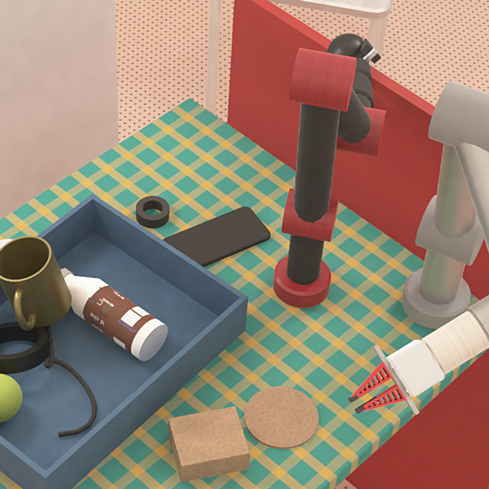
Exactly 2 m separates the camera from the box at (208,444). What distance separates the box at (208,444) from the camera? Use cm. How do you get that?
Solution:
Distance from the camera: about 200.0 cm (given)
No estimate is needed, so the answer is 200.0 cm.
